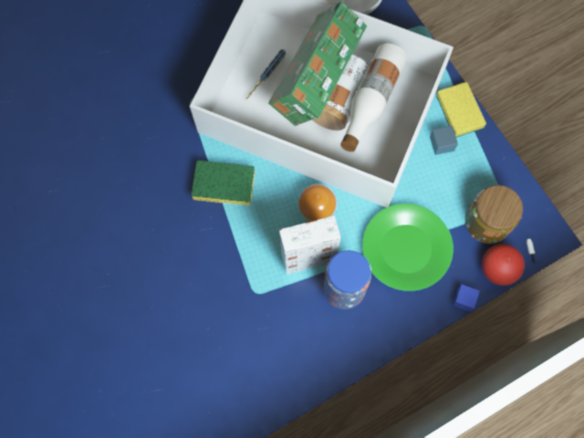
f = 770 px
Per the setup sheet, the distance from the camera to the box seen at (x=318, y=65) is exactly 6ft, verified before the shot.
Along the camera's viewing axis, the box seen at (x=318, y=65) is 6ft out.
